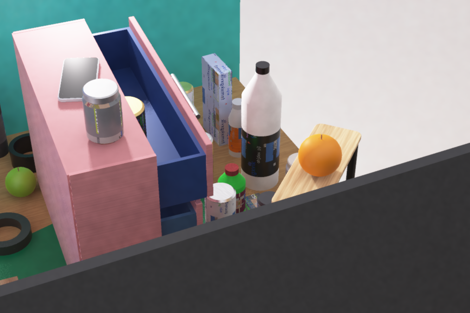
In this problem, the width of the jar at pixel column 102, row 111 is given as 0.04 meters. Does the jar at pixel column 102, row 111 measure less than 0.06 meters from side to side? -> Yes
